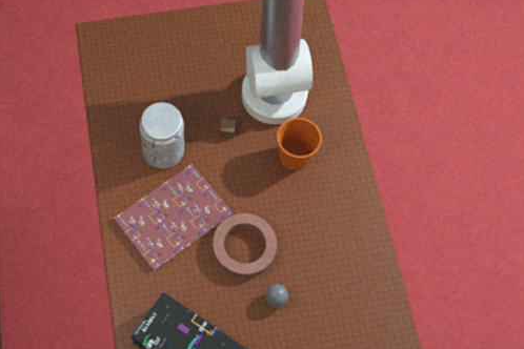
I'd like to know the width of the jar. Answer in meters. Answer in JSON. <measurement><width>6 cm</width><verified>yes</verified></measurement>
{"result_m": 0.06}

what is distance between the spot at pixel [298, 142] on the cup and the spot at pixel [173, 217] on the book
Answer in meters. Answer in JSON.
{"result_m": 0.22}

